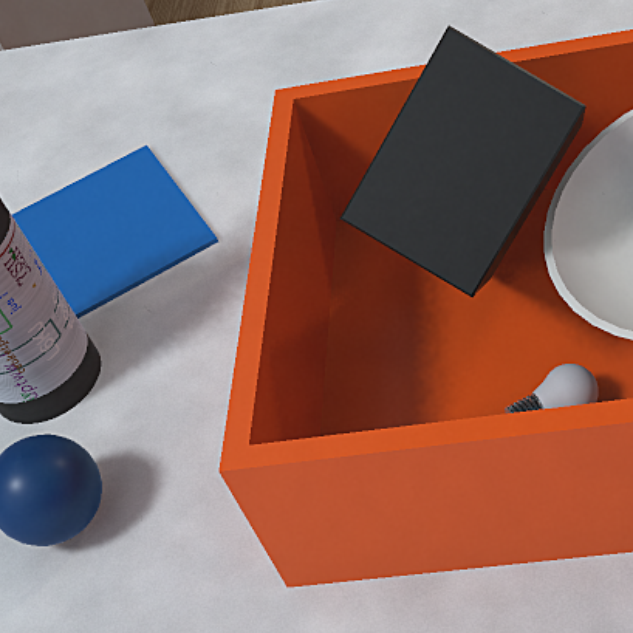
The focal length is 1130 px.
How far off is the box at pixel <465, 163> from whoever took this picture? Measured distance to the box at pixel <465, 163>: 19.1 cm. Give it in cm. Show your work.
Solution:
Depth = 19.1 cm (as stated)
No estimate is needed, so the answer is 19.1 cm.
